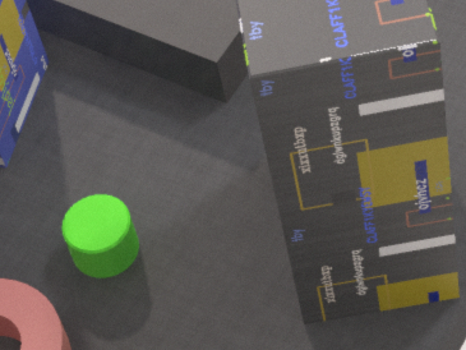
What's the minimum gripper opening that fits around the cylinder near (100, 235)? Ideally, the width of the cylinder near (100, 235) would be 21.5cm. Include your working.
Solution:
Depth ≈ 71.0 cm
Edge pixels: (68, 247), (132, 225)
Span in the image = √((132 - 68)² + (247 - 225)²) = 68 px
Focal length ≈ 1650 px
Actual span = depth × span in the image / focal length = 71.0 × 68 / 1650 = 2.9 cm
